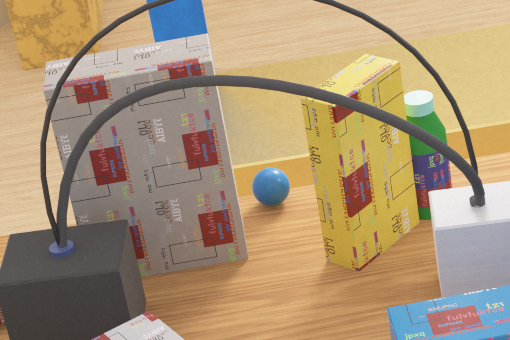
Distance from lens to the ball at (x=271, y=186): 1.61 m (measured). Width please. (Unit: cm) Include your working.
Depth = 161.0 cm (from the question)
Edge pixels: (252, 186), (289, 186)
Size in the image = 289 - 252 = 37 px
Focal length ≈ 1580 px
True size = depth × size in the image / focal length = 161.0 × 37 / 1580 = 3.8 cm
